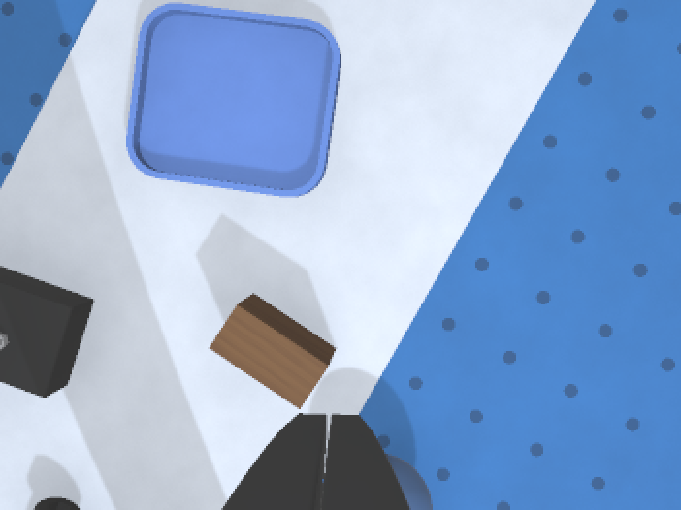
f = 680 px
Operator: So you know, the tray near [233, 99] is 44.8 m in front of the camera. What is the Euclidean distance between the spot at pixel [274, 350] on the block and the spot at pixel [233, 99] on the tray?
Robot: ~16.6 cm.
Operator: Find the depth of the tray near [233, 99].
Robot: That 44.8 m doesn't fit this picture. I'd estimate 44.8 cm.
